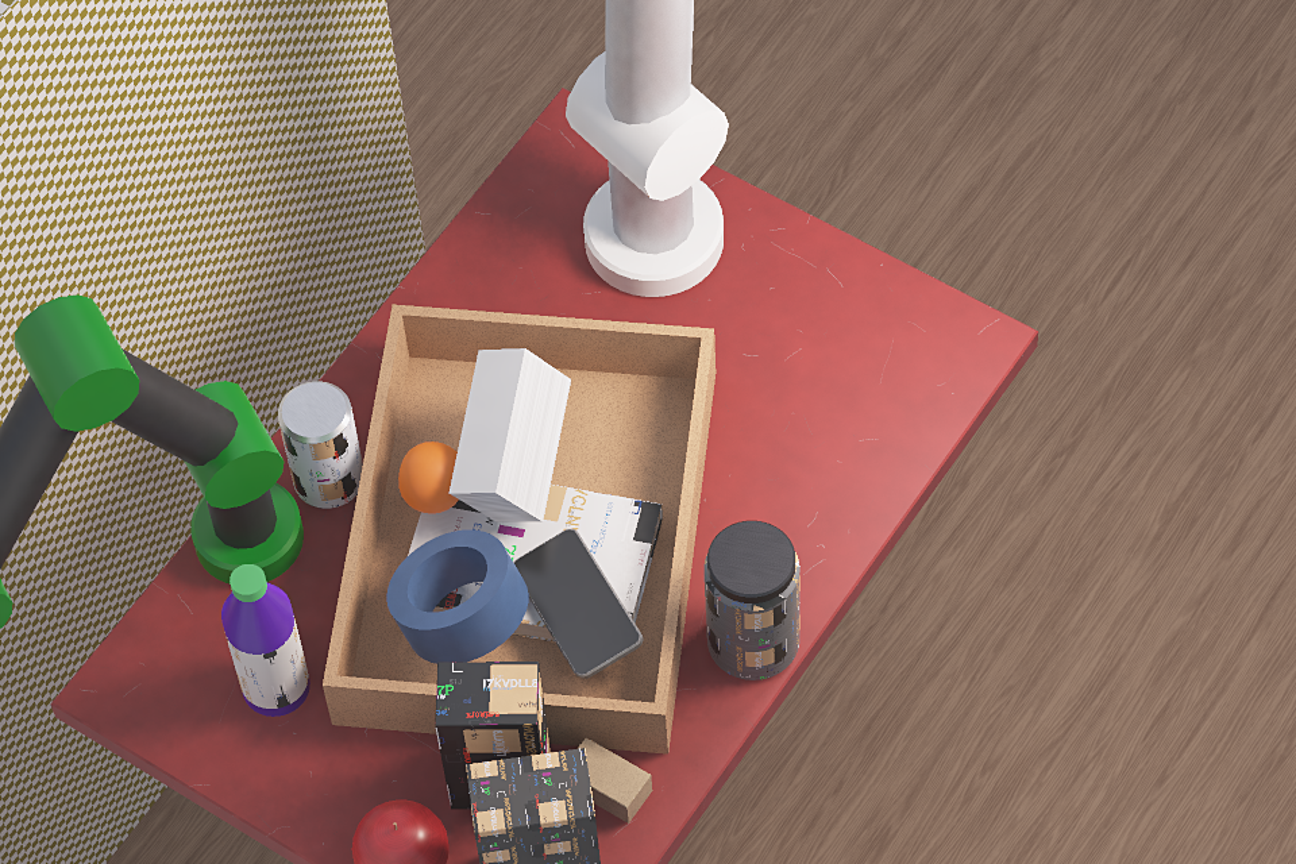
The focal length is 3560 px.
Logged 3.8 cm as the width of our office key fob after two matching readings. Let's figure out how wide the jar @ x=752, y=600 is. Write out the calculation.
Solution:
Distance: about 307.1 cm
Opposite edges: (705, 601), (799, 599)
Apparent size = sqrt((799 - 705)^2 + (601 - 599)^2) = 94 px
True size = distance * apparent size / focal length = 307.1 * 94 / 3560 = 8.1 cm
